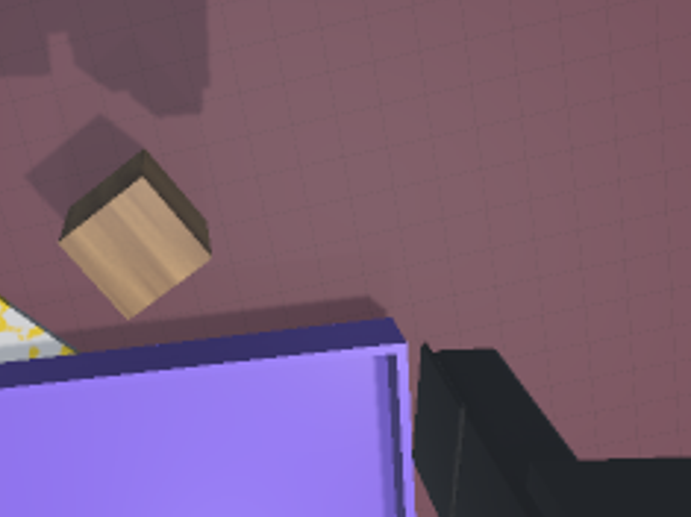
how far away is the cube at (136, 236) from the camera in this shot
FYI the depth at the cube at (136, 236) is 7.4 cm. 7.4 cm.
